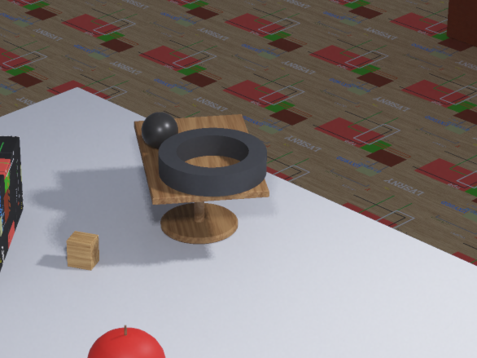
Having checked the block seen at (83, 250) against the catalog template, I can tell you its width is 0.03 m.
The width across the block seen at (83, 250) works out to 0.03 m.
